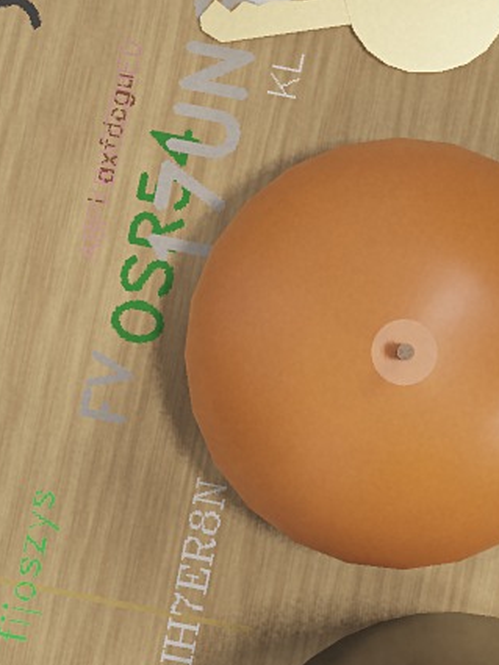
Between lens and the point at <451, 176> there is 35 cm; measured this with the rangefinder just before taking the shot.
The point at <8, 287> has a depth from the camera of 39.2 cm.
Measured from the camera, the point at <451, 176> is 35 cm away.
